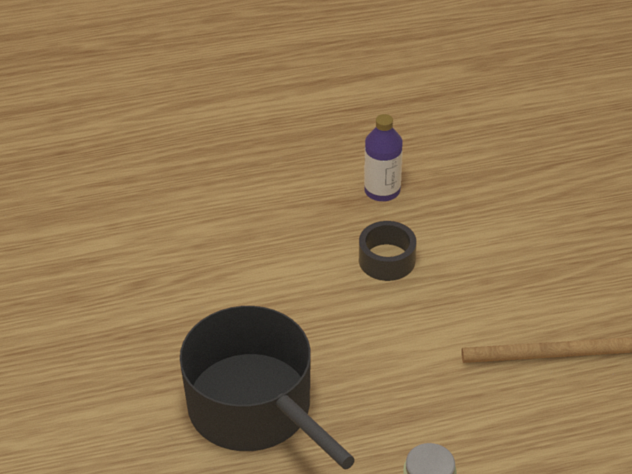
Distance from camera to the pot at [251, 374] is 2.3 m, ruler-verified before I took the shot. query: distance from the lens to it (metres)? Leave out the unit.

2.3

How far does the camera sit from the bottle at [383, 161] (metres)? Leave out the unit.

2.52

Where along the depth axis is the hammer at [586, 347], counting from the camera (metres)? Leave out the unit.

2.31

